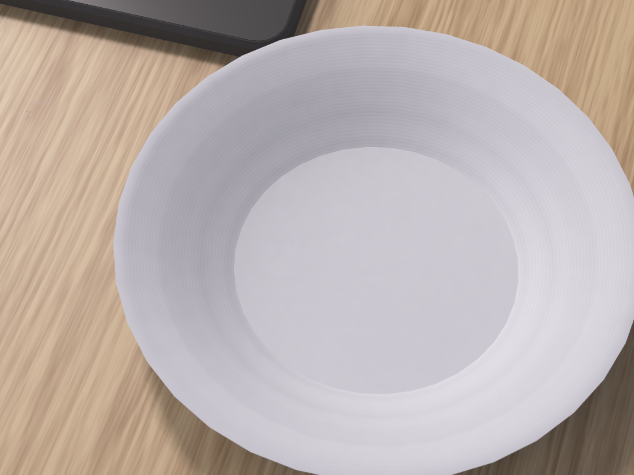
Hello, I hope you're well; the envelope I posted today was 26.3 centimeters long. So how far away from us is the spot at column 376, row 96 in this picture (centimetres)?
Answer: ~43.2 centimetres
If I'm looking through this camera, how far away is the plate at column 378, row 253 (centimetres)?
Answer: ~41.4 centimetres
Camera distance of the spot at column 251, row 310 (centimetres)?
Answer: ~40.5 centimetres
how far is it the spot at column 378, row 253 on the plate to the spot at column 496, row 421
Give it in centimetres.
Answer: ~6.3 centimetres
